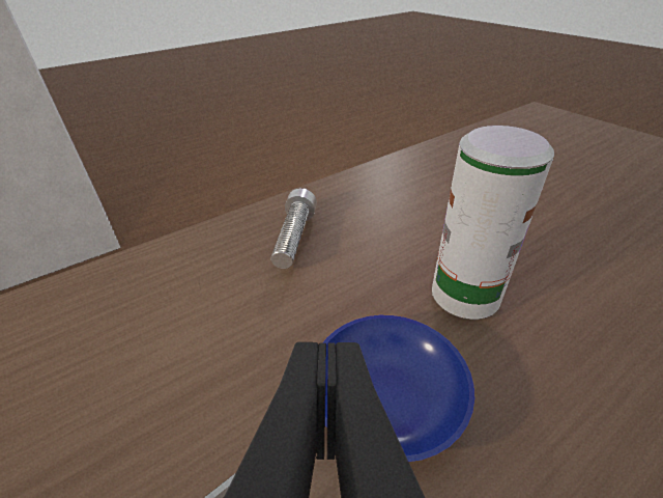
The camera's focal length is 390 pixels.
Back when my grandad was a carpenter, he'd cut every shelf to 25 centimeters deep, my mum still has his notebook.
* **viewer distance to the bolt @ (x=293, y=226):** 35.7 centimeters.
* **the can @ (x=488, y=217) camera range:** 23.5 centimeters.
